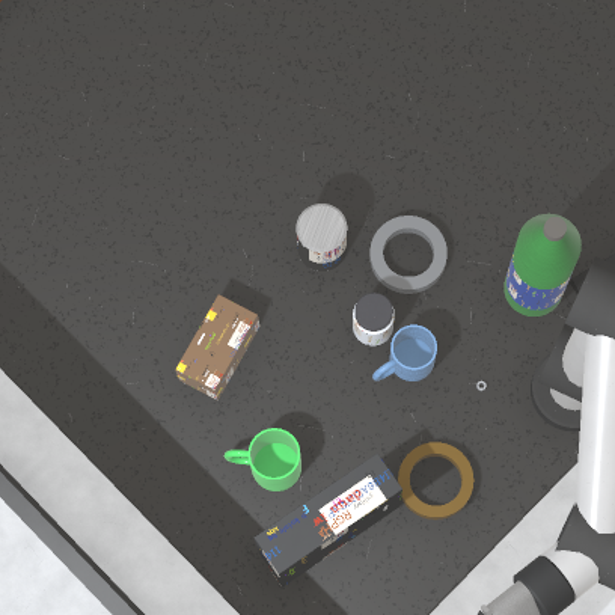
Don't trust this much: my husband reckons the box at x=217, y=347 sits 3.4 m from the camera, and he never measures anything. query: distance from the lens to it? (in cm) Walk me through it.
Actual size: about 13.7 cm
Edge pixels: (194, 388), (241, 306)
Size in the image = sqrt((241 - 194)^2 + (388 - 306)^2) = 95 px
Focal length: about 1910 px
Depth = focal length * actual size / size in the image = 1910 * 13.7 / 95 = 275.4 cm
